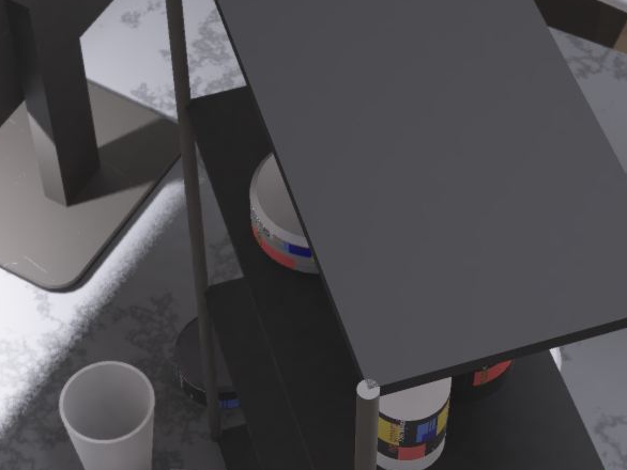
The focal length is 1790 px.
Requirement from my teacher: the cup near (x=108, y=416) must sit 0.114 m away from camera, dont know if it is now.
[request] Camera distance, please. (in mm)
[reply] 1493 mm
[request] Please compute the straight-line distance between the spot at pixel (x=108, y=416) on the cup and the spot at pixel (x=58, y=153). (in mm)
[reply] 253 mm
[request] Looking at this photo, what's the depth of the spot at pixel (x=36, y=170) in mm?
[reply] 1686 mm
